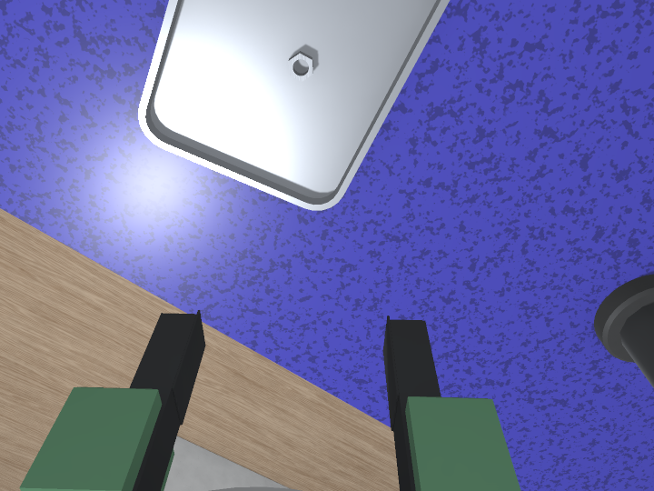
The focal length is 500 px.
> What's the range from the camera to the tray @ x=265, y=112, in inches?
14.2
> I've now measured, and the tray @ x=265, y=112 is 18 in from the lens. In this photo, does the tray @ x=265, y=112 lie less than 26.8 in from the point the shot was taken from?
Yes.
